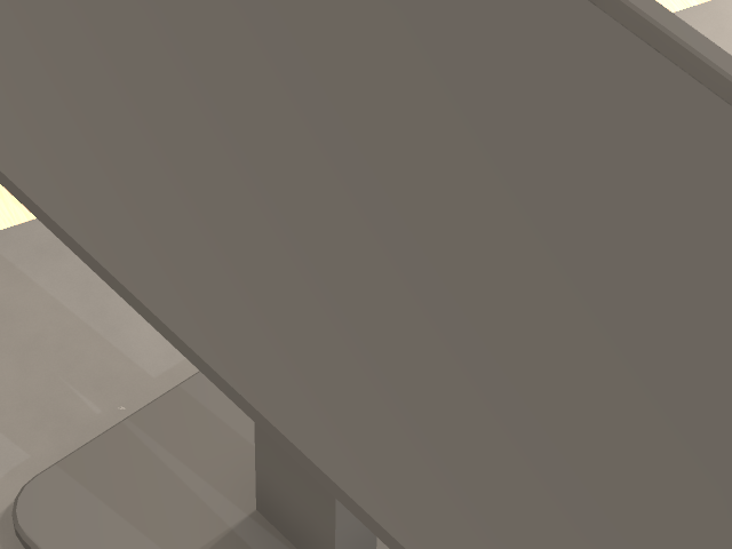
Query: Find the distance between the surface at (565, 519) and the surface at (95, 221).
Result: About 29.9 centimetres apart.
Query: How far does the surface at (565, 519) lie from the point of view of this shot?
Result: Around 94 centimetres.
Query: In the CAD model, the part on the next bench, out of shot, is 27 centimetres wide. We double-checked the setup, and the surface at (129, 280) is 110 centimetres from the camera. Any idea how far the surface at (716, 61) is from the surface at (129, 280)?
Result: It comes to 44 centimetres.
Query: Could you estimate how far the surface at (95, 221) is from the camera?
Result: Depth: 109.7 centimetres.
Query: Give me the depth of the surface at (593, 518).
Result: The depth is 88.9 centimetres.
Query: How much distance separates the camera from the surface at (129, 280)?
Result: The camera is 110 centimetres from the surface at (129, 280).
